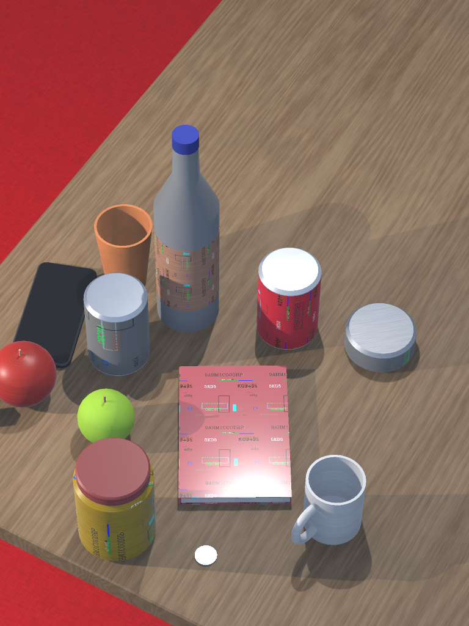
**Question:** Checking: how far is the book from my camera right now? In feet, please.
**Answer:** 6.7 feet

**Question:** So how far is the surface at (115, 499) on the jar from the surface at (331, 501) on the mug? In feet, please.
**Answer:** 0.9 feet

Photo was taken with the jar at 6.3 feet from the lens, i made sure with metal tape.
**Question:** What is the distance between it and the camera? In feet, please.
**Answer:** 6.3 feet

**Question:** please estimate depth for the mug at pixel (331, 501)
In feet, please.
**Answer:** 6.8 feet

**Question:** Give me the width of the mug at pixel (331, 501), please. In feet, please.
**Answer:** 0.2 feet

